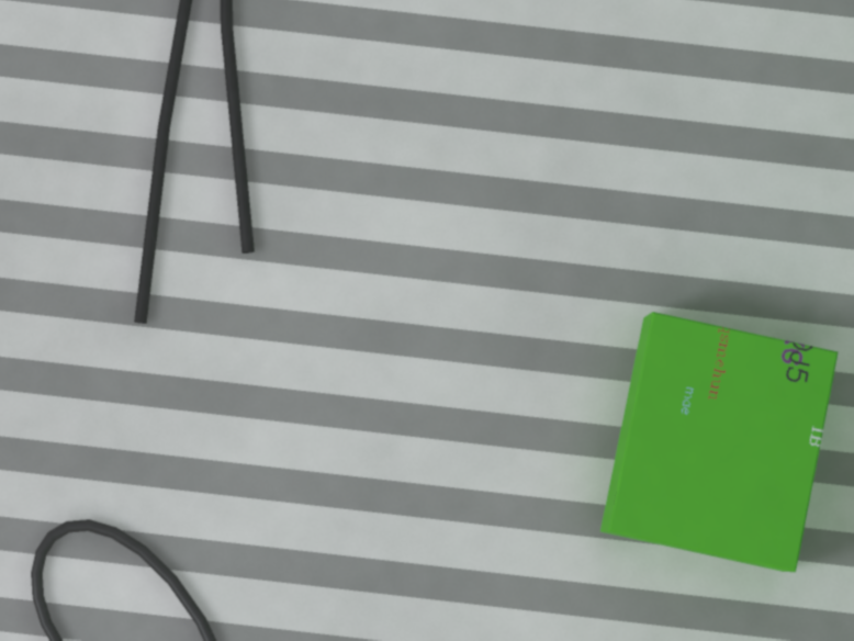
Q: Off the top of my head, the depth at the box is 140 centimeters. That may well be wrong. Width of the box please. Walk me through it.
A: Depth ≈ 100.1 cm
Opposite edges: (623, 422), (816, 461)
Apparent size = √((816 - 623)² + (461 - 422)²) = 197 px
Focal length ≈ 2660 px
Physical size = depth × apparent size / focal length = 100.1 × 197 / 2660 = 7.4 cm
